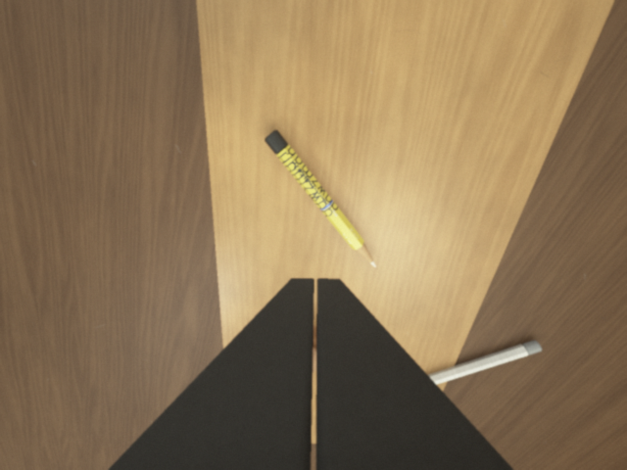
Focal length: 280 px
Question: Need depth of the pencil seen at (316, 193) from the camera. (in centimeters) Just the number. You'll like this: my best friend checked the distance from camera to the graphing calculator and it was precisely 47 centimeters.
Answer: 18

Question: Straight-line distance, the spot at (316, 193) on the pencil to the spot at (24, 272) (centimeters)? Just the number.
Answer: 24.5

